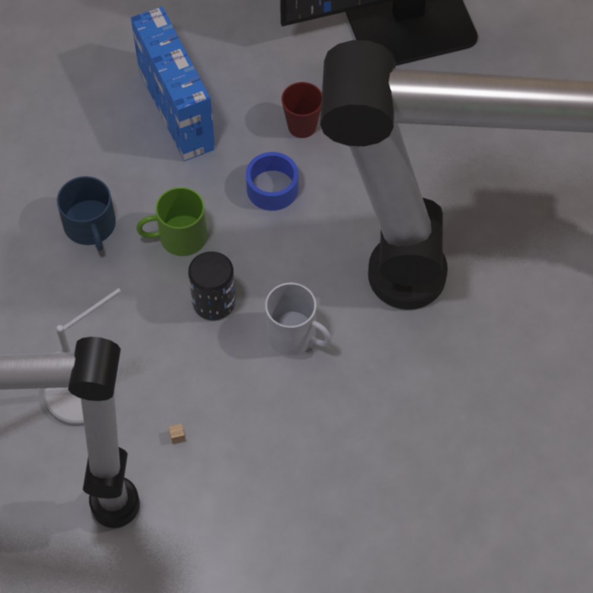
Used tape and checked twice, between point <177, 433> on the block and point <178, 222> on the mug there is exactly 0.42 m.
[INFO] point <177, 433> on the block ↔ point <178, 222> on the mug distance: 0.42 m
